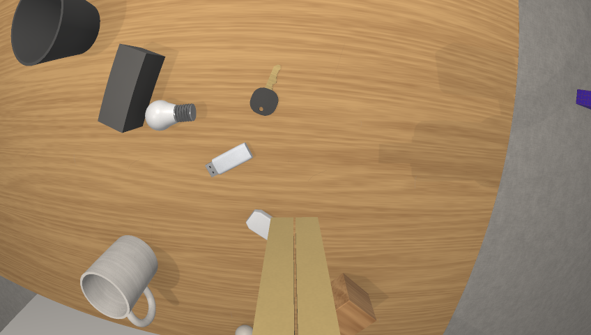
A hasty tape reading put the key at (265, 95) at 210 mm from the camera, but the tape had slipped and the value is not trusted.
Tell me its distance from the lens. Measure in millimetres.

About 260 mm.

